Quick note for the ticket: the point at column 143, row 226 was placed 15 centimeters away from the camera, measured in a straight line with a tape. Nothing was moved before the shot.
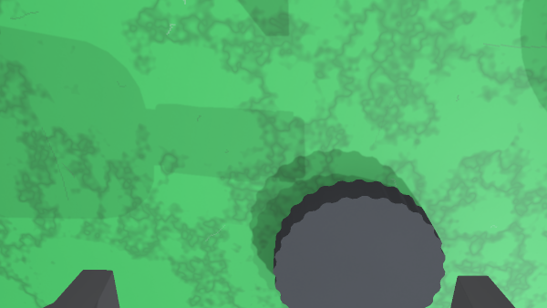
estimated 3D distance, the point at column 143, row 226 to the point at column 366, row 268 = 7 centimeters
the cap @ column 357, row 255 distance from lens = 14 centimeters
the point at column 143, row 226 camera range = 15 centimeters
